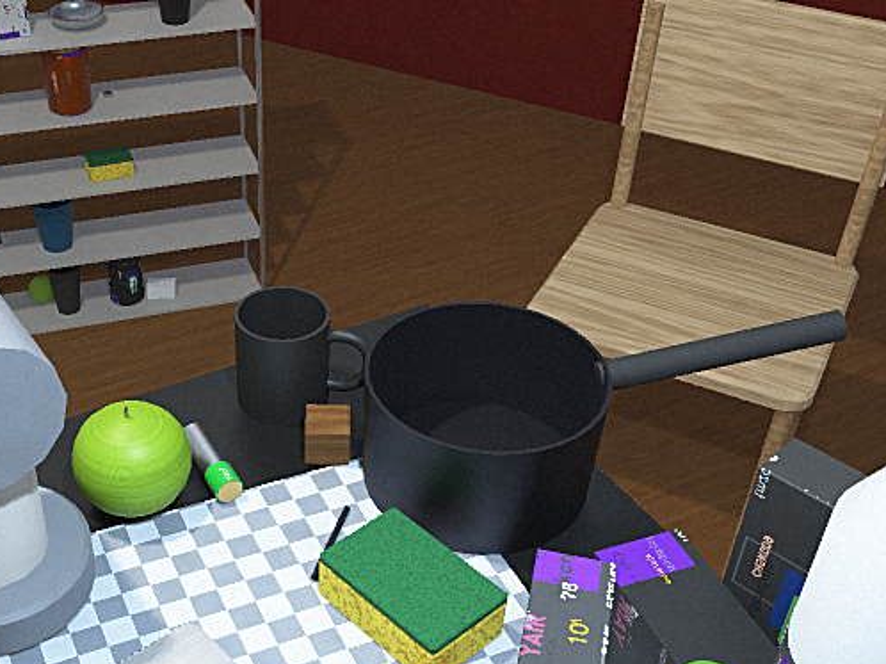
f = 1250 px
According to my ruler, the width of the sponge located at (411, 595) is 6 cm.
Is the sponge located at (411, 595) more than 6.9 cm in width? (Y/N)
N.
